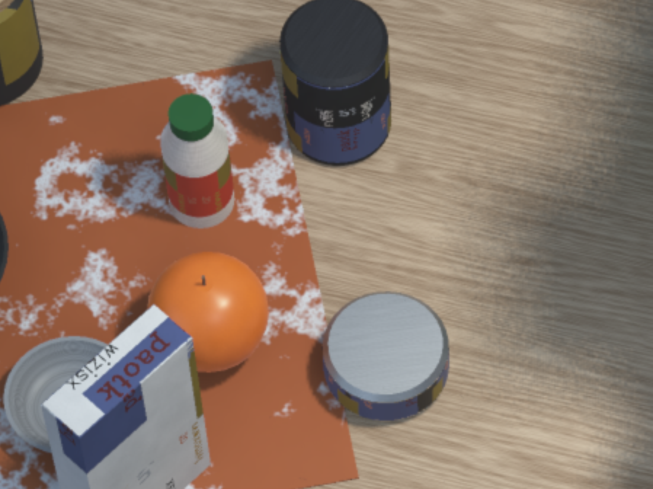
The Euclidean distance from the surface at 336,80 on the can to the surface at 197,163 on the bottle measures 11cm.
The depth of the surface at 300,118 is 248cm.
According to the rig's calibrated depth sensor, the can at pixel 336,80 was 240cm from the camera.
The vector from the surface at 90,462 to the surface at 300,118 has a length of 34cm.
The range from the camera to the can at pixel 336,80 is 240cm.
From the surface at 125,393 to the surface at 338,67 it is 32cm.
